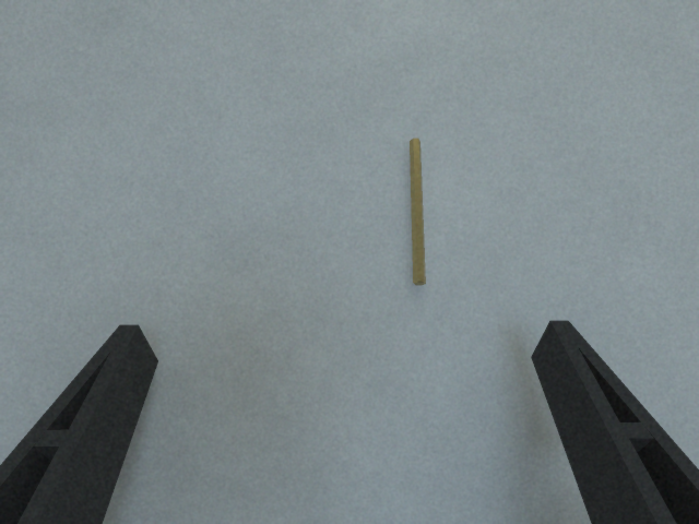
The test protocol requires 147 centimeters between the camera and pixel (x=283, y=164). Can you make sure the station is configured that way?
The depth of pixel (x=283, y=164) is 14 centimeters.
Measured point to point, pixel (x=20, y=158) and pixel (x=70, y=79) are 4 centimeters apart.
